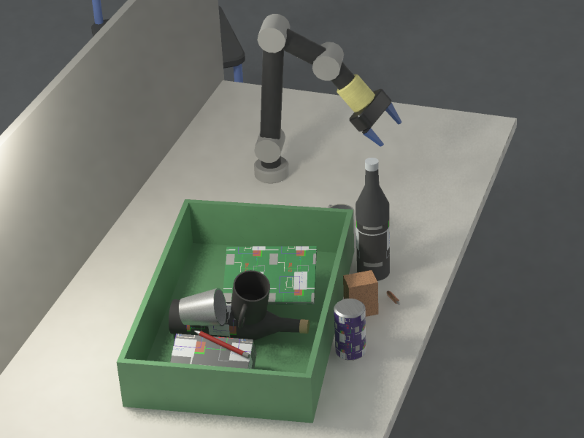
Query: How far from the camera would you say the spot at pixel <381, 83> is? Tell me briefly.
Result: Depth: 5.46 m.
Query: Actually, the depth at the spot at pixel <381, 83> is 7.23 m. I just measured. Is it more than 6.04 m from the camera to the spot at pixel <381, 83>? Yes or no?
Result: Yes.
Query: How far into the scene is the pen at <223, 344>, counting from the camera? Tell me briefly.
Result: 4.11 m from the camera.
